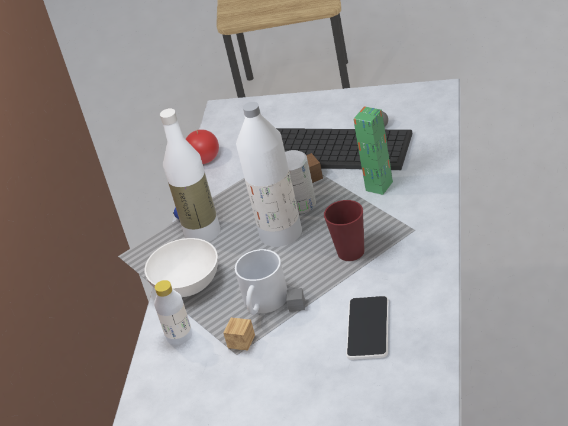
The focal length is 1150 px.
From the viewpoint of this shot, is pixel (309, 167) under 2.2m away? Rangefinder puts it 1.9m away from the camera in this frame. Yep
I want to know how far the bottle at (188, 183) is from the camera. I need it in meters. 1.8m
